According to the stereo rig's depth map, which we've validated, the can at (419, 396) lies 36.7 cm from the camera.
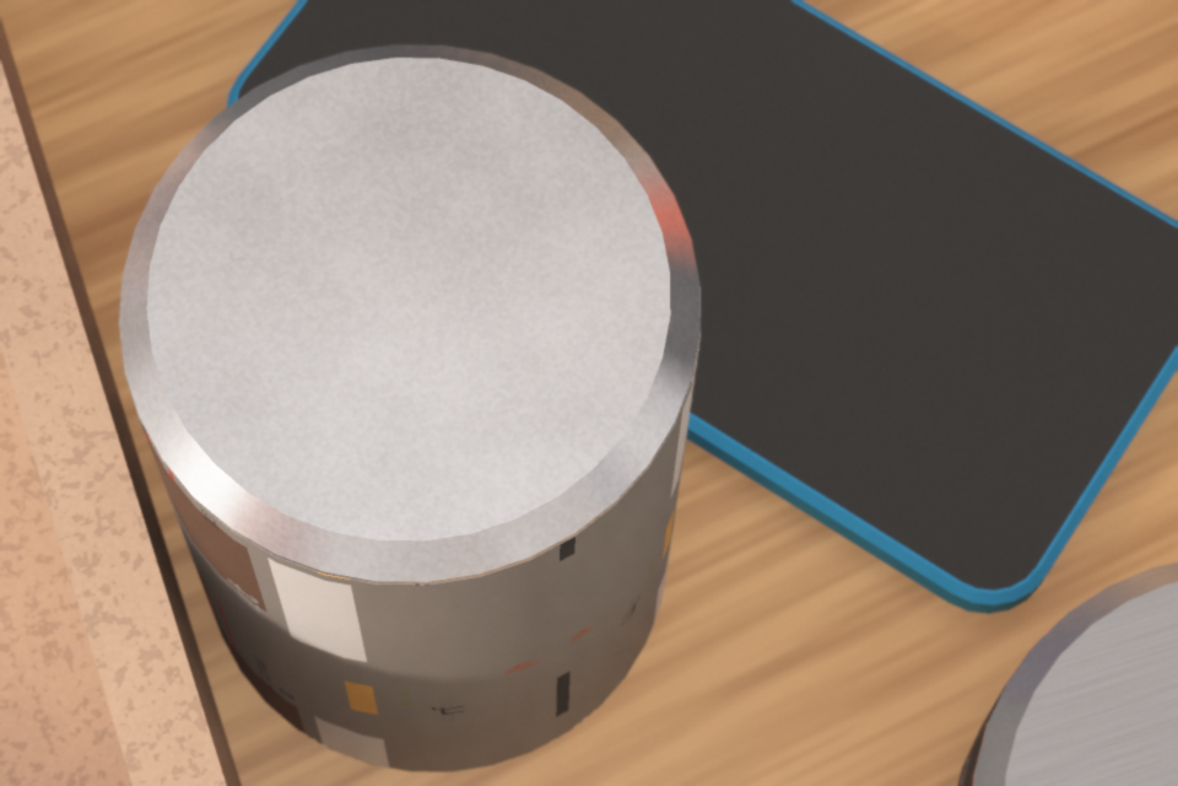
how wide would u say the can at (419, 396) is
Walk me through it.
Distance from the camera = 36.7 cm, as given
Endpoints: (170, 501), (699, 301)
Span in the image = sqrt((699 - 170)^2 + (501 - 301)^2) = 566 px
Focal length ≈ 2860 px
True span = distance from the camera * span in the image / focal length = 36.7 * 566 / 2860 = 7.3 cm
